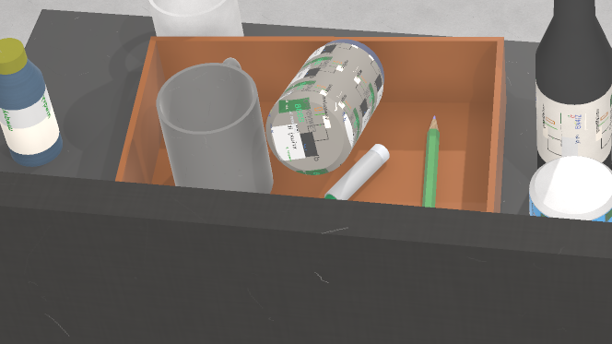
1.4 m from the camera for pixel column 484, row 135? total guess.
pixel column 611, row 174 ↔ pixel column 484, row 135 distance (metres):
0.22
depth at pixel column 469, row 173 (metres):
1.49
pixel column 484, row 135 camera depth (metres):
1.51
